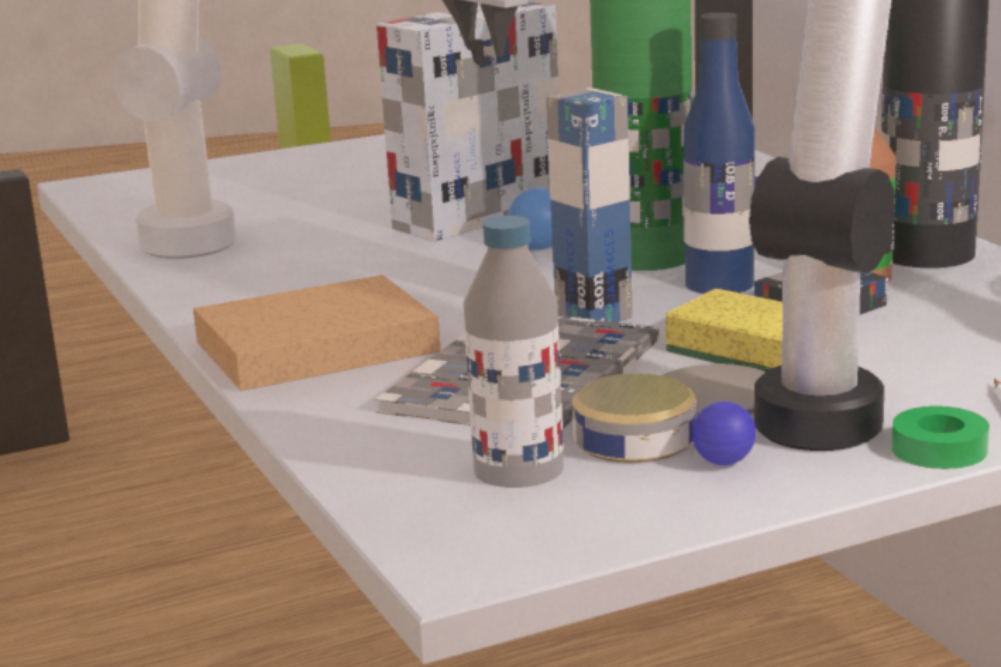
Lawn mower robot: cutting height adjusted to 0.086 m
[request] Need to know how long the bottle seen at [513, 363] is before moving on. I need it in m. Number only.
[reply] 0.179
